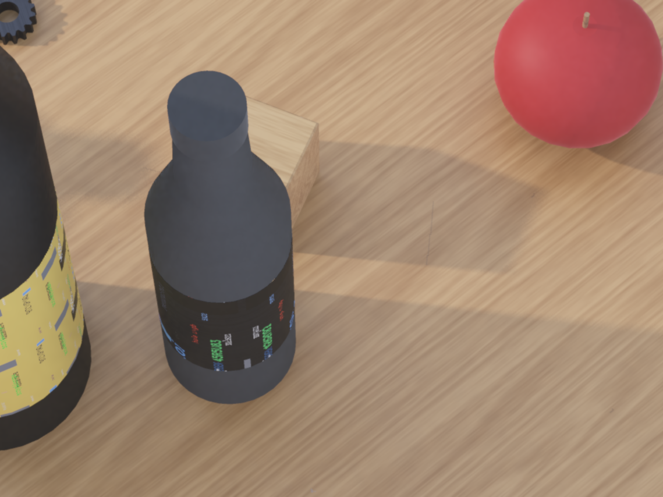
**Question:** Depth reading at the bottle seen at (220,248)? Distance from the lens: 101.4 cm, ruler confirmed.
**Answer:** 101.4 cm

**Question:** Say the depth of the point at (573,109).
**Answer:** approx. 115.3 cm

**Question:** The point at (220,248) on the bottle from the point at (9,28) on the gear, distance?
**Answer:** approx. 26 cm

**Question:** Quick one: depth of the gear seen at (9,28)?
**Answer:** approx. 122.4 cm

